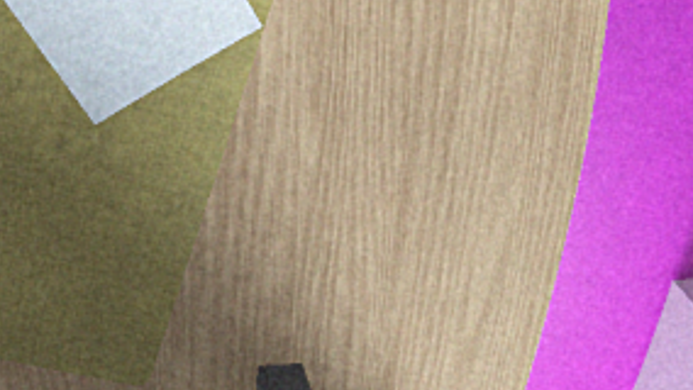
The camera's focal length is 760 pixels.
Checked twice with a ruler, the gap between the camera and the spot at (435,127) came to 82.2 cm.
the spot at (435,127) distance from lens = 82.2 cm
